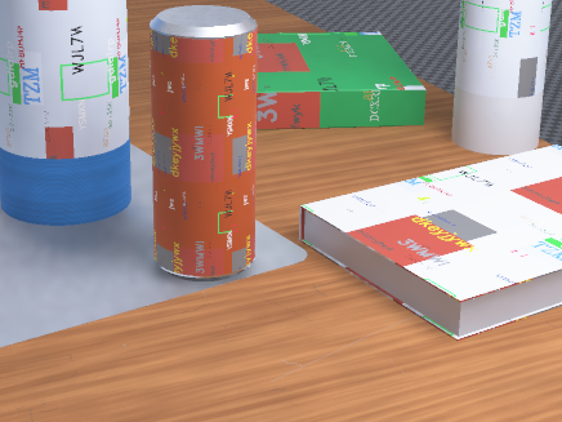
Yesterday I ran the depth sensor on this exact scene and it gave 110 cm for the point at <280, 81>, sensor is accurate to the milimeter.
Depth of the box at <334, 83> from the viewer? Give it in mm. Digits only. 1099
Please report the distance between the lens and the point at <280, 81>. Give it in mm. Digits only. 1100
